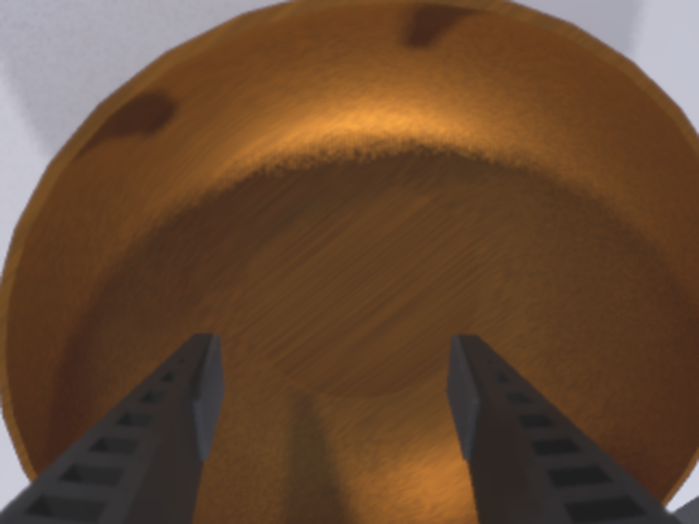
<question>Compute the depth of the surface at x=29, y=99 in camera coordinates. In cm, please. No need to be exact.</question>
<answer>approximately 17 centimeters</answer>
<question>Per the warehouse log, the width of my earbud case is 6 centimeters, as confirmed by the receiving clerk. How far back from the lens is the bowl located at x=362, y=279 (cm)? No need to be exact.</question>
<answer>approximately 20 centimeters</answer>
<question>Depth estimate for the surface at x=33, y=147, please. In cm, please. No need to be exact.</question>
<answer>approximately 18 centimeters</answer>
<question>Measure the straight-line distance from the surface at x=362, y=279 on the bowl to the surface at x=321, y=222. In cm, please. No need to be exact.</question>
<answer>approximately 2 centimeters</answer>
